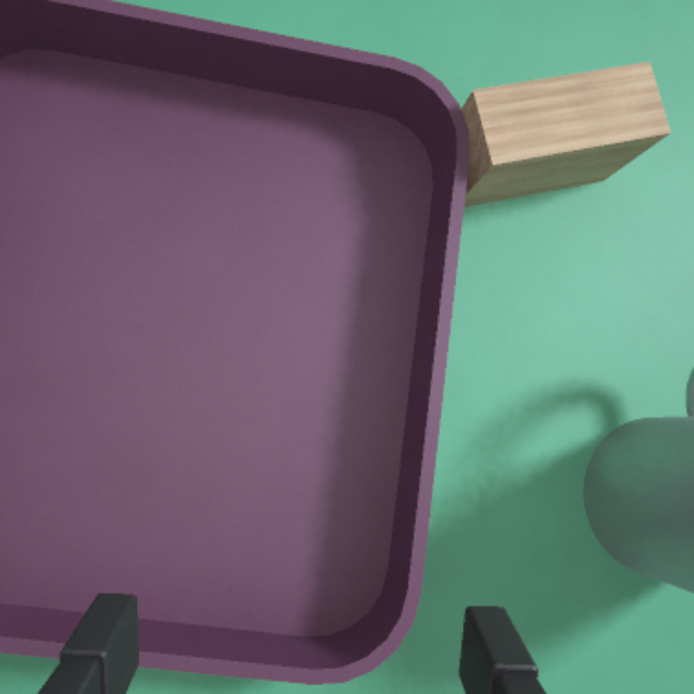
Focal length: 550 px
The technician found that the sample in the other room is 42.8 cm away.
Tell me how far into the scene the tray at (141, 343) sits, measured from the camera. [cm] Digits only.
24.8
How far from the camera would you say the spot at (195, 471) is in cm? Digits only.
24.4
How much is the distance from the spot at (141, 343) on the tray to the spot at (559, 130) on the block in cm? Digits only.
20.7
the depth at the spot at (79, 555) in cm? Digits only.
23
